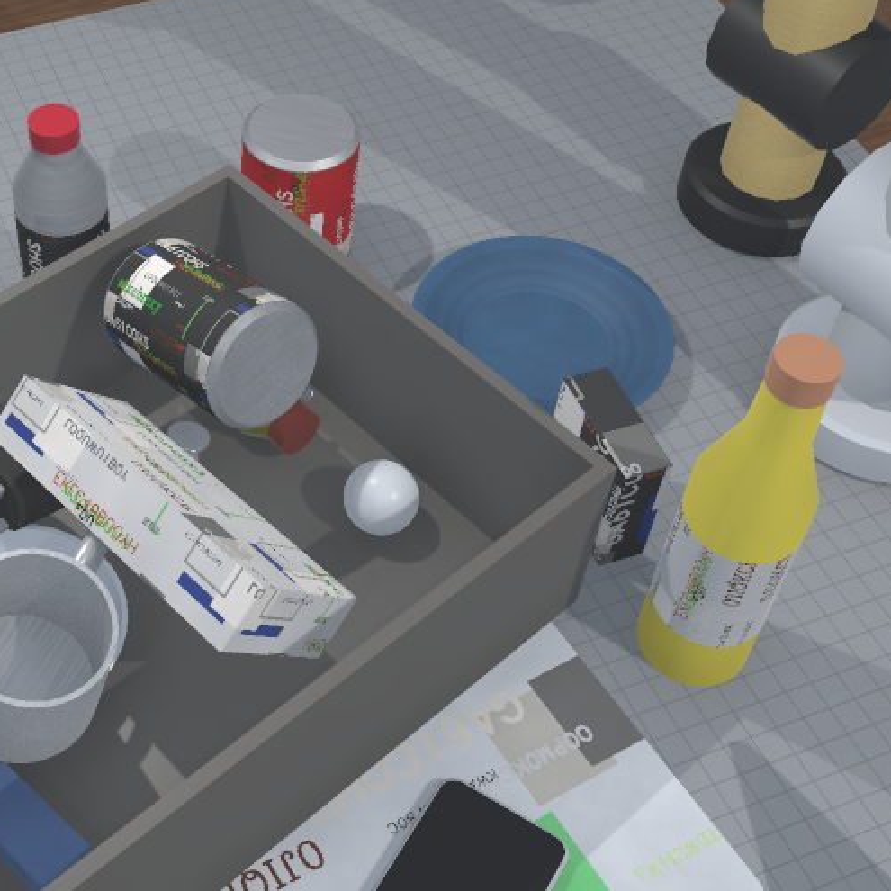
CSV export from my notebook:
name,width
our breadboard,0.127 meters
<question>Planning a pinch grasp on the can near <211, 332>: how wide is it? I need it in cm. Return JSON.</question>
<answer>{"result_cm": 6.9}</answer>
